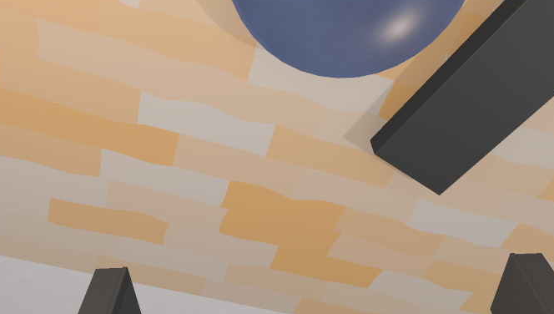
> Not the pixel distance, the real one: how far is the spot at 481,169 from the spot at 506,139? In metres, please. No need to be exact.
0.03 m
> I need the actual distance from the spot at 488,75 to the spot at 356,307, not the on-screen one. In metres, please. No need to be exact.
0.3 m
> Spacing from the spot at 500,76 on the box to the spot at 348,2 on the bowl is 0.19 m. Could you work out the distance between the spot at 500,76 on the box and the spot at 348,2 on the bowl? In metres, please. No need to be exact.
0.19 m
